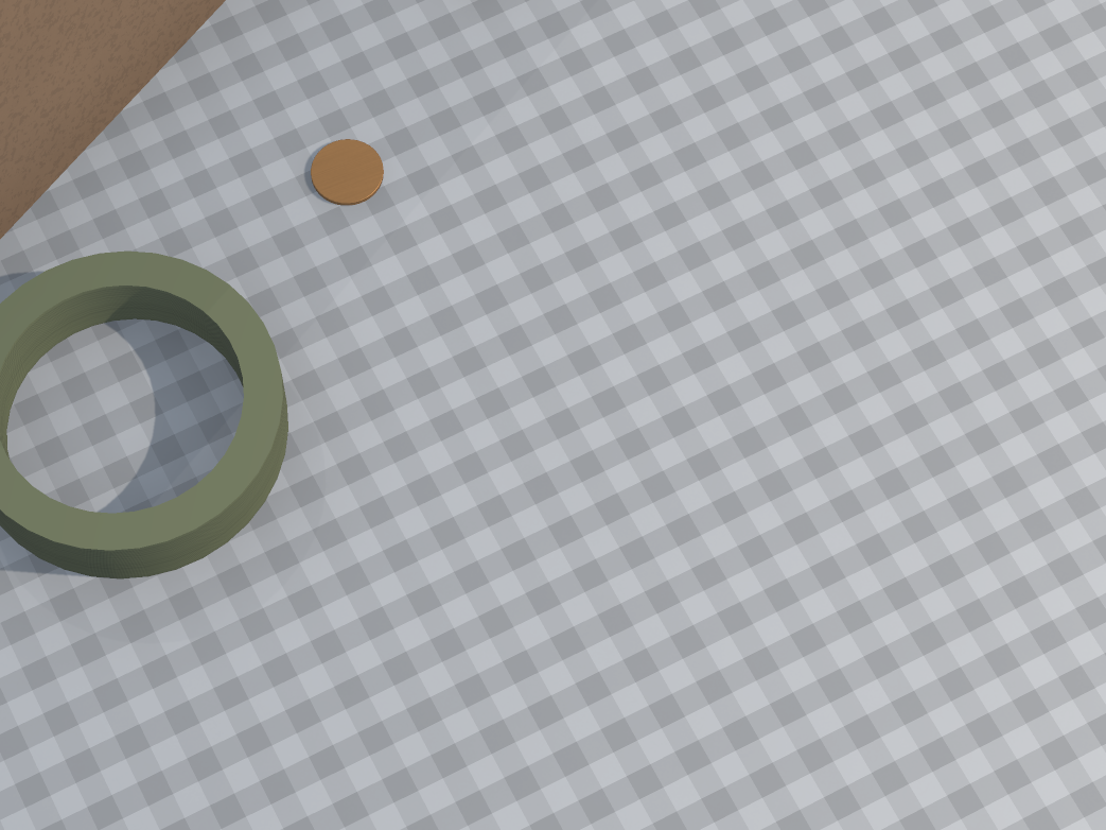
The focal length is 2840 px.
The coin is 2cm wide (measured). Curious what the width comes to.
2cm
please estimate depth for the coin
79cm from the camera.
